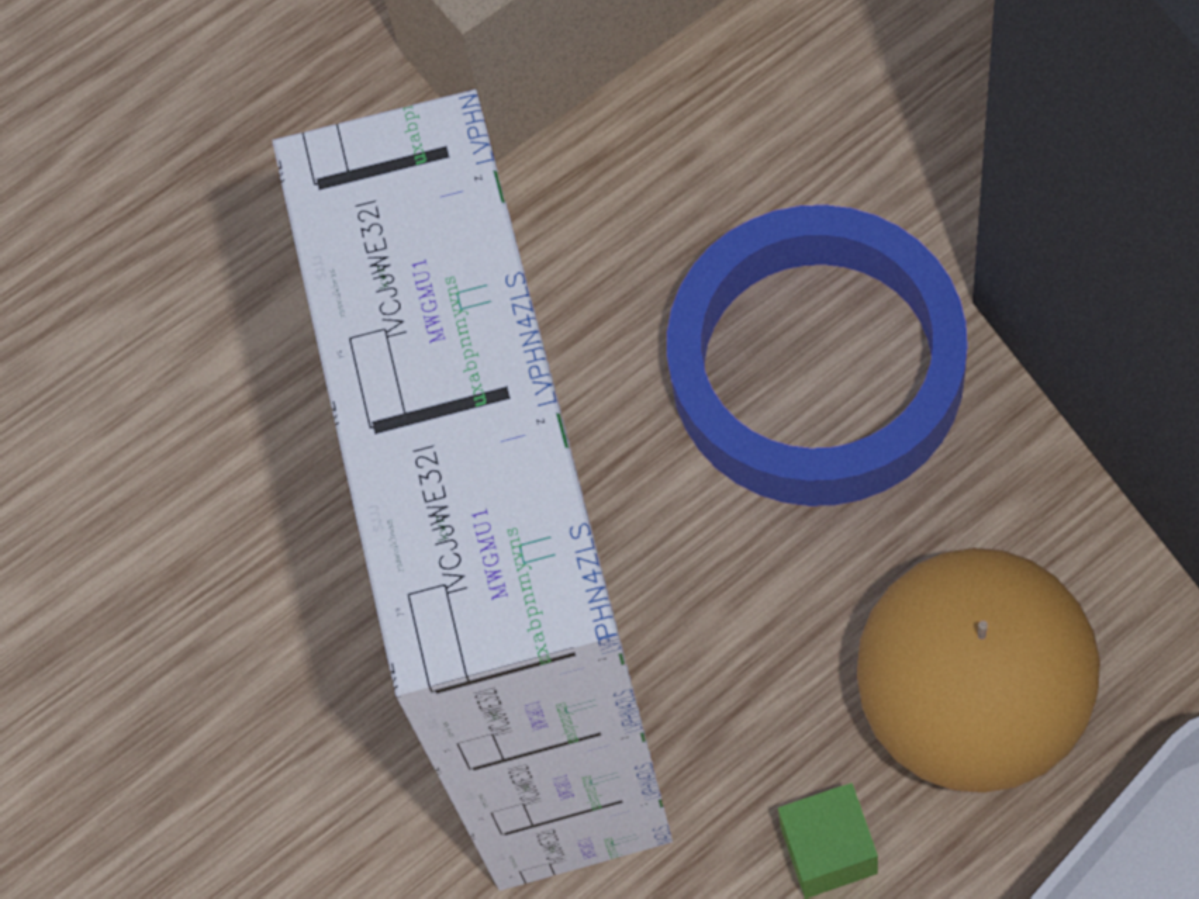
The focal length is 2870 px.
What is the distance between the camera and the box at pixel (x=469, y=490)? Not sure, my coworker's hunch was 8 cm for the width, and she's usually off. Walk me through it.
Real size ≈ 5.6 cm
Endpoints: (357, 522), (575, 466)
Apparent size = √((575 − 357)² + (522 − 466)²) = 225 px
Distance from the camera = focal length × real size ÷ apparent size = 2870 × 5.6 ÷ 225 = 71.4 cm
